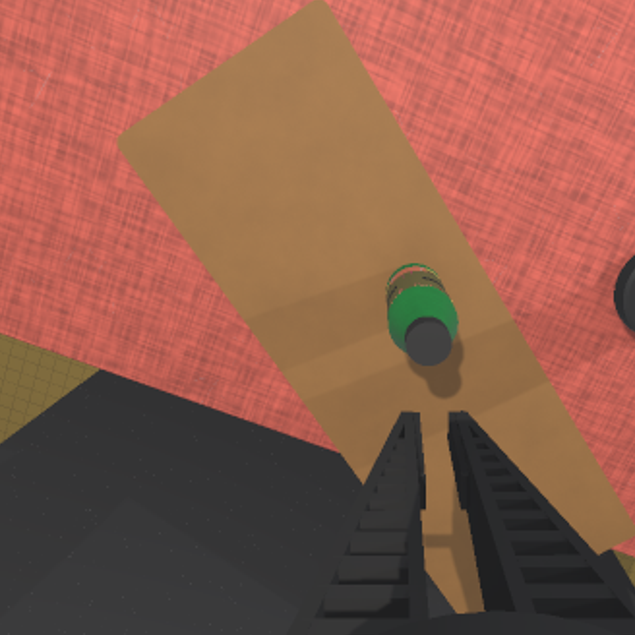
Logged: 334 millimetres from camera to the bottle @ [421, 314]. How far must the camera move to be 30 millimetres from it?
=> 304 millimetres
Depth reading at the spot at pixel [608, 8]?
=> 363 millimetres
